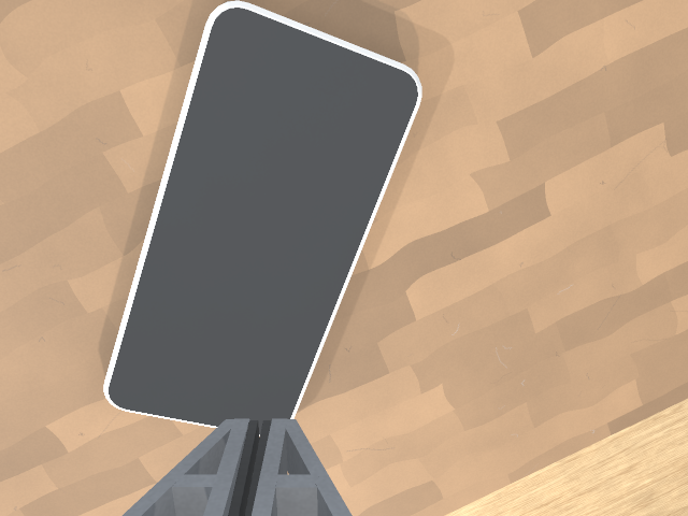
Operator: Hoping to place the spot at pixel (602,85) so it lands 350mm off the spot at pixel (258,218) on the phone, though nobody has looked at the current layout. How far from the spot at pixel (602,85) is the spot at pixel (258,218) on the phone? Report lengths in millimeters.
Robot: 139
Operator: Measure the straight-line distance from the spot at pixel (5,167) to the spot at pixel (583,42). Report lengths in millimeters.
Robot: 208
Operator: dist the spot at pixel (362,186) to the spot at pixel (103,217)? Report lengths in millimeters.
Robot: 93
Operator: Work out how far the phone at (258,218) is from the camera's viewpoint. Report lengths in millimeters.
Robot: 225
